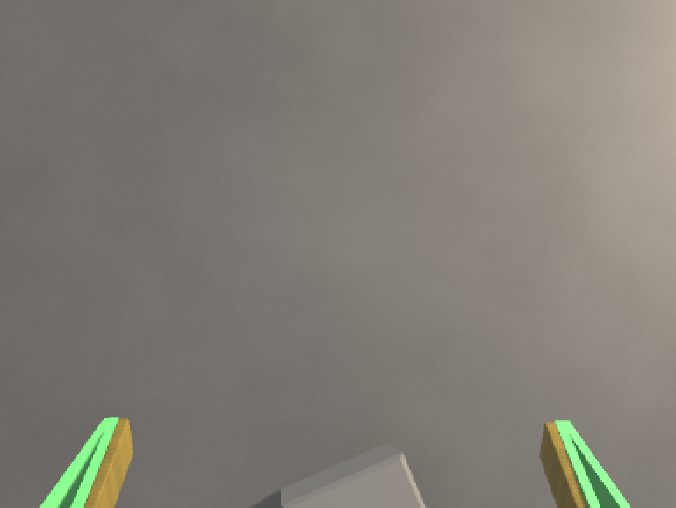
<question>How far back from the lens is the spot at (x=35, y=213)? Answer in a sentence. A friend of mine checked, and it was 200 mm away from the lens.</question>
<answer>Relative to the camera, the spot at (x=35, y=213) sits at a depth of 200 mm.</answer>
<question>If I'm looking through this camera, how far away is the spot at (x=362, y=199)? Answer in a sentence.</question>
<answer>In camera coordinates, the spot at (x=362, y=199) has a depth of 207 mm.</answer>
